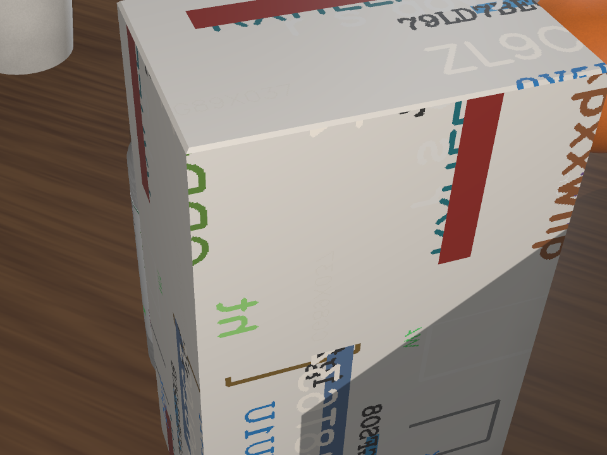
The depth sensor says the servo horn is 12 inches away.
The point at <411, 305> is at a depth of 9 inches.
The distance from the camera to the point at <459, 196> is 8.3 inches.
